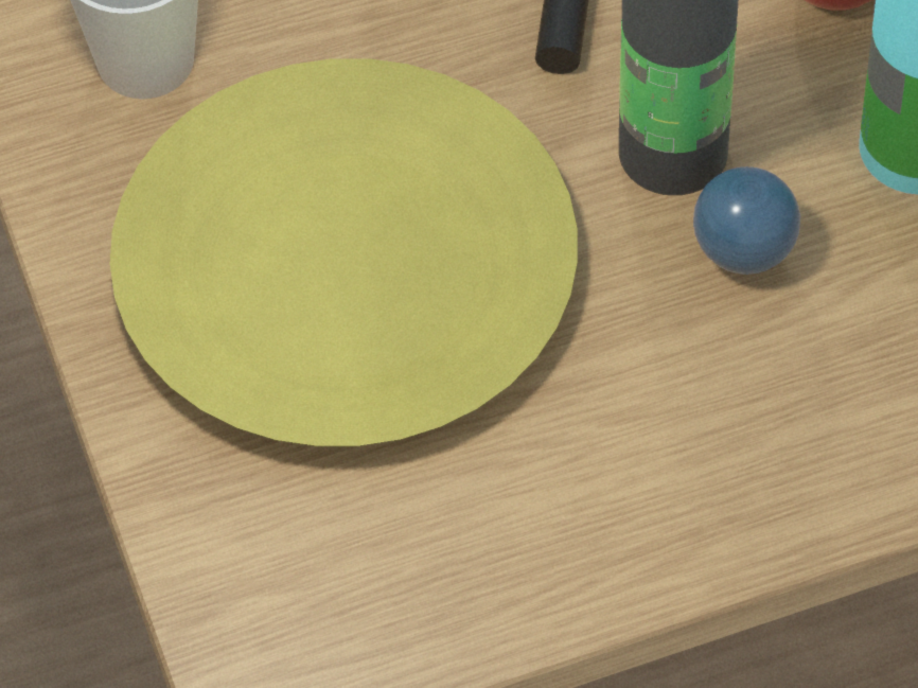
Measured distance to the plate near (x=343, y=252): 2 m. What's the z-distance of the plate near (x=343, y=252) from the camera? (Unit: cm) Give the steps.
Distance ≈ 200.0 cm (given)
Answer: 200.0 cm
